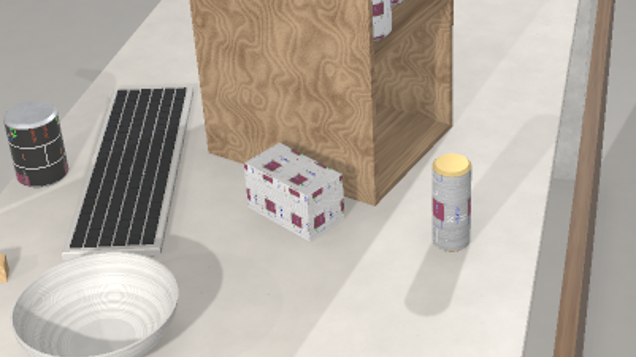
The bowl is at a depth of 4.9 feet.
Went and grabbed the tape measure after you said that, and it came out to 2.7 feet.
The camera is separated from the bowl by 2.7 feet.
